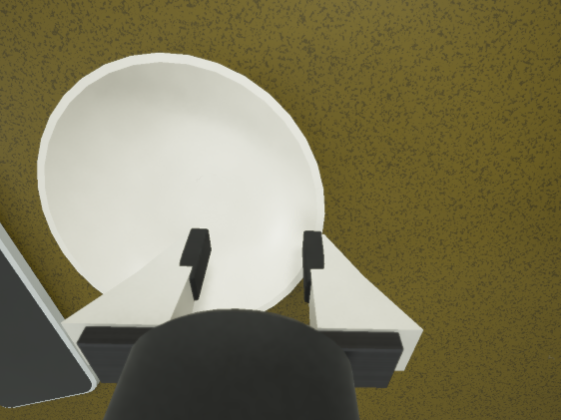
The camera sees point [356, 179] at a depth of 15.8 centimetres.
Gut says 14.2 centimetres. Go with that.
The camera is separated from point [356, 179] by 15.8 centimetres.
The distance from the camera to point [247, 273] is 16.8 centimetres.
